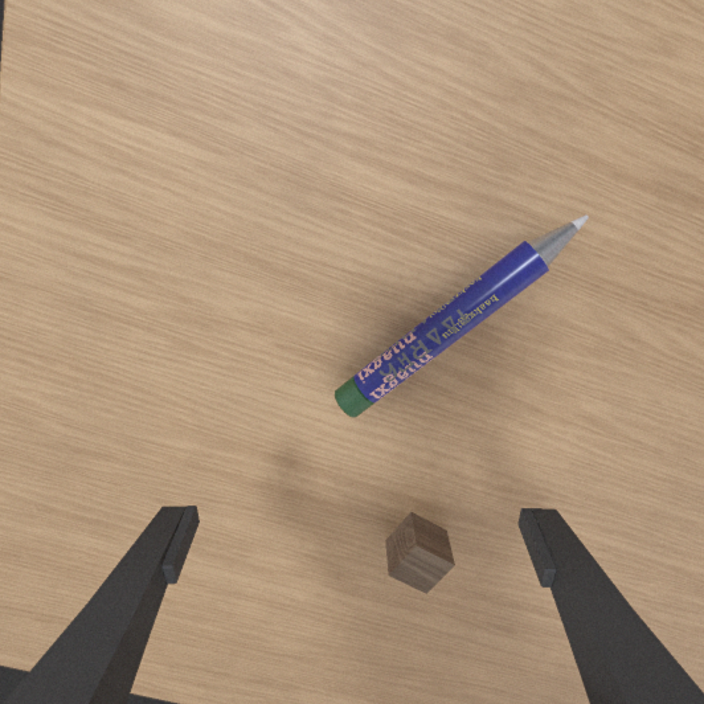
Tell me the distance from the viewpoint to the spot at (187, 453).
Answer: about 275 millimeters
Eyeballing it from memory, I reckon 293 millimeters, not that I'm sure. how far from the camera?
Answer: about 275 millimeters
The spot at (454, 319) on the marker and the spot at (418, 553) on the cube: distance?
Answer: about 132 millimeters
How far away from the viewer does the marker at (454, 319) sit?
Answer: about 226 millimeters
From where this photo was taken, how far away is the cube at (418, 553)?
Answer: about 271 millimeters
